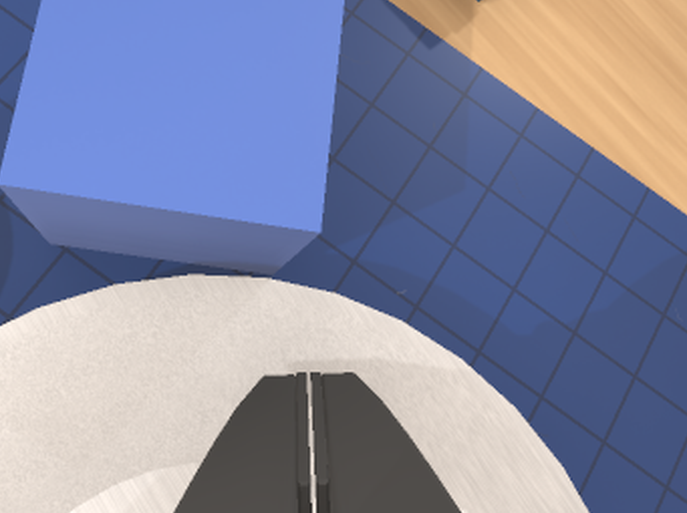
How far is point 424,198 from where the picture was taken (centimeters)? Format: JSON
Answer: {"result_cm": 16}
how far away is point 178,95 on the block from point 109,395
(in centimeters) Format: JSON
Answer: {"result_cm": 6}
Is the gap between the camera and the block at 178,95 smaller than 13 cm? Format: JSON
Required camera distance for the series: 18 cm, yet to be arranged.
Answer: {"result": true}
